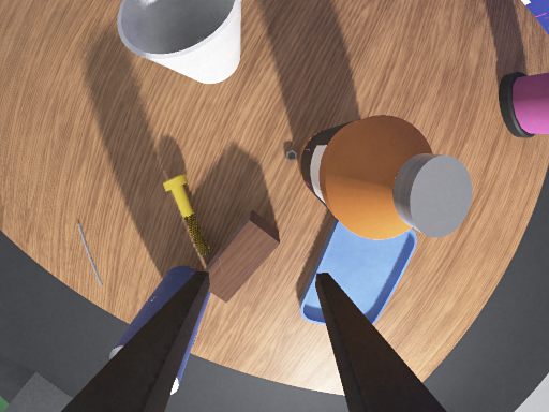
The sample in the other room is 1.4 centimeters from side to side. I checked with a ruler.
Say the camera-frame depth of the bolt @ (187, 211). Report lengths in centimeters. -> 22.7 centimeters
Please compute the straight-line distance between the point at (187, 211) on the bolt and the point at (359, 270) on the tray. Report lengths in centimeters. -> 18.6 centimeters
